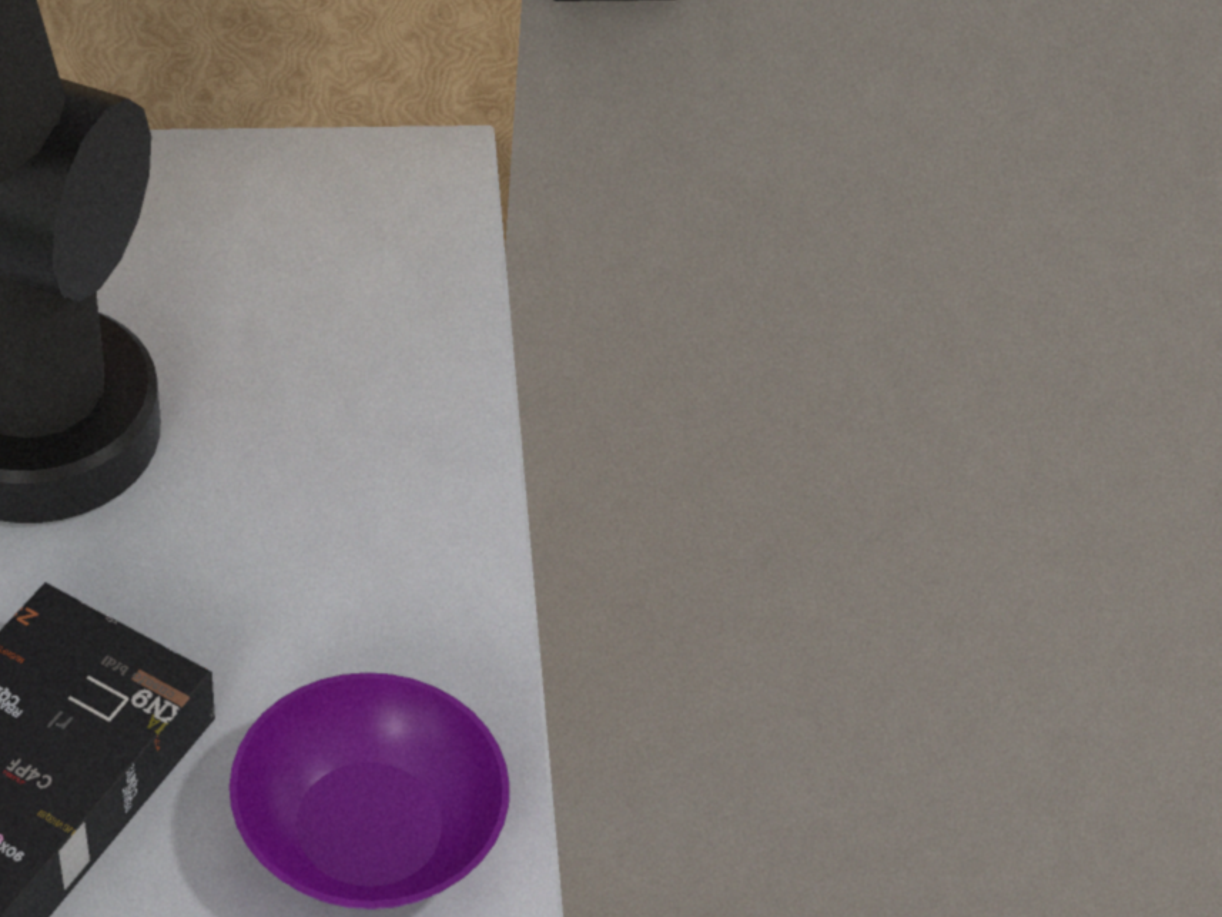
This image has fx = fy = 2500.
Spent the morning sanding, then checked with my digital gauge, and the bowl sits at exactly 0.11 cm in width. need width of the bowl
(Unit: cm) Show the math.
0.11 cm can't be right, so I'll go by the picture.
Distance ≈ 98.9 cm
Edges: (230, 790), (509, 790)
Span in the image = 509 - 230 = 279 px
Real span = distance * span in the image / focal length = 98.9 * 279 / 2500 = 11.0 cm
